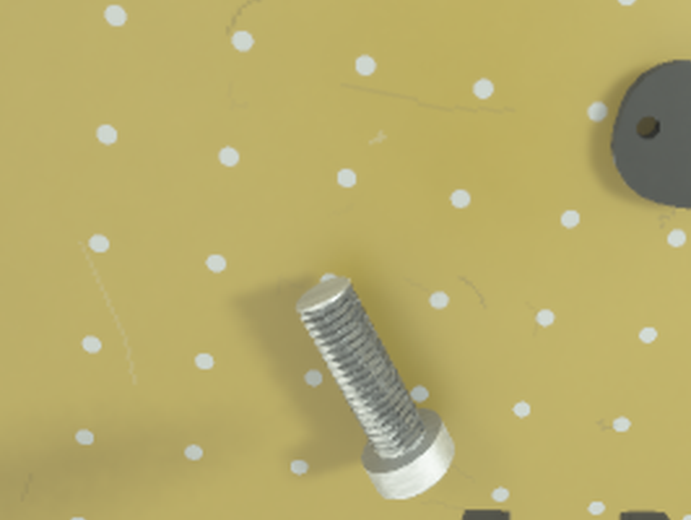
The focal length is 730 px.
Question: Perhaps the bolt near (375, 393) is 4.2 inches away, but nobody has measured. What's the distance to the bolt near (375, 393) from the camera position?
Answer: Its depth is about 5.1 inches.

